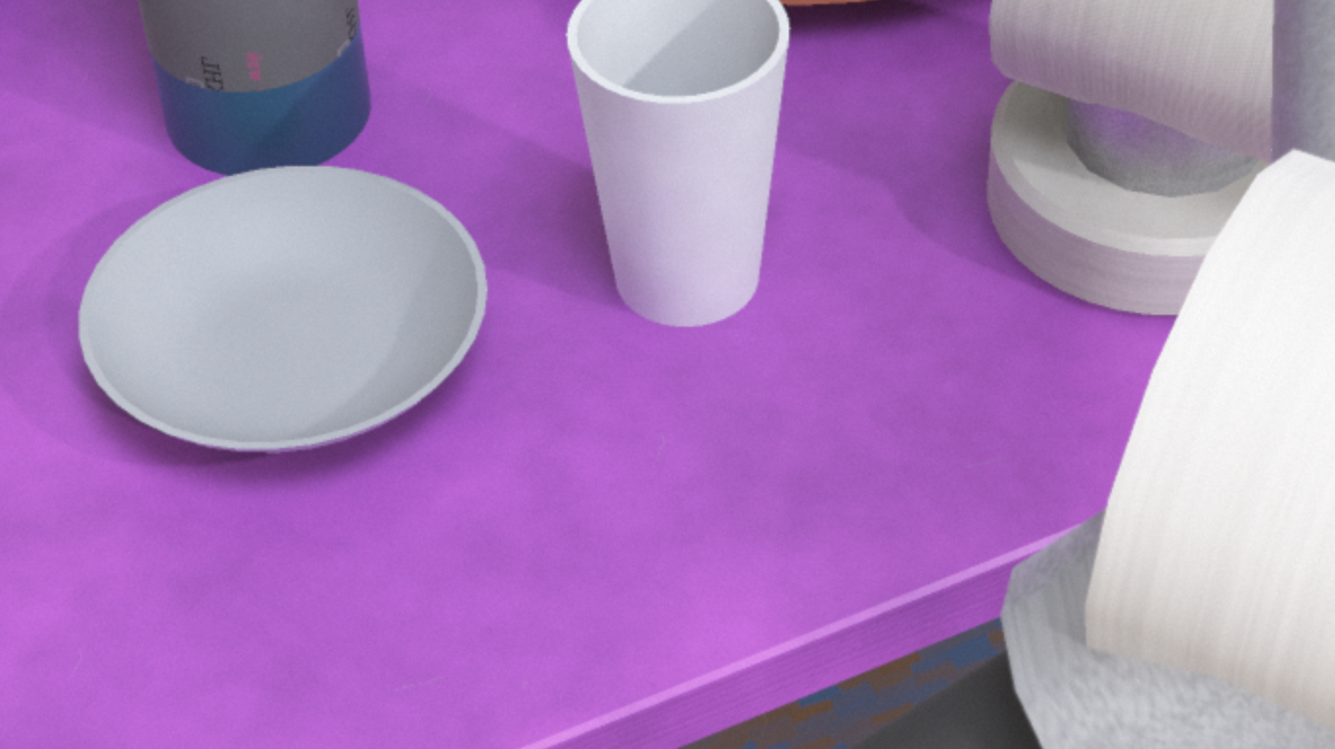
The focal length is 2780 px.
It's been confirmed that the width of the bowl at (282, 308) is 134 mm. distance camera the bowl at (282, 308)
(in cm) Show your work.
Physical span = 13.4 cm, as given
Opposite edges: (81, 308), (484, 308)
Span in pixels = 484 - 81 = 403 px
Depth = focal length × physical span / span in pixels = 2780 × 13.4 / 403 = 92.4 cm
